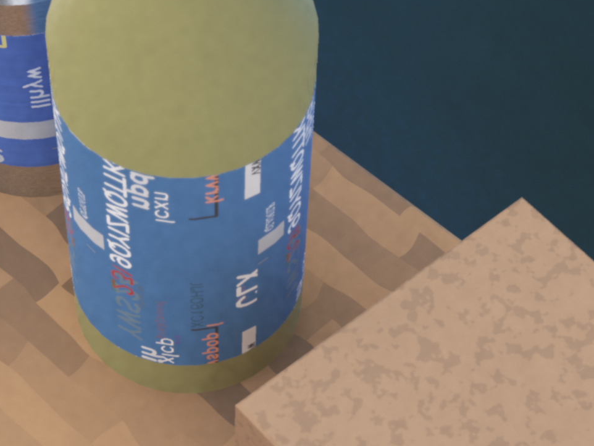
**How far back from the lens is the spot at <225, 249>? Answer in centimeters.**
roughly 48.1 centimeters

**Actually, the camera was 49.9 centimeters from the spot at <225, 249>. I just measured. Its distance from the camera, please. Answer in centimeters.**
49.9 centimeters

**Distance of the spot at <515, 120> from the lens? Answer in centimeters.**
roughly 115.7 centimeters

